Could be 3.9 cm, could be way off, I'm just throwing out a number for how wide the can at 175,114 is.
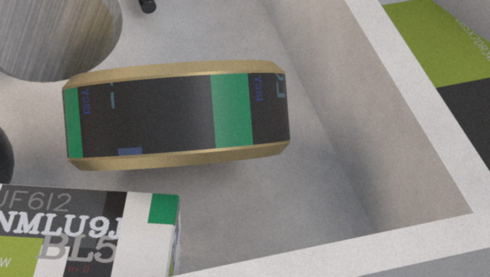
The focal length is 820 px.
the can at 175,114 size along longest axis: 8.1 cm
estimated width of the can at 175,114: 3.5 cm
